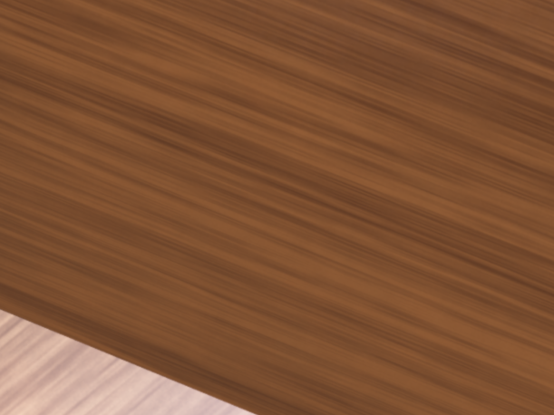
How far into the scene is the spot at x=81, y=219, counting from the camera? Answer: 65 centimeters
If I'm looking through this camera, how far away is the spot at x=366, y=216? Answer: 57.5 centimeters
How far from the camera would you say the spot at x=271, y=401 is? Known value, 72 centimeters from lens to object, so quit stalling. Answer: 72 centimeters
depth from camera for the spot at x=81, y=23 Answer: 54.4 centimeters
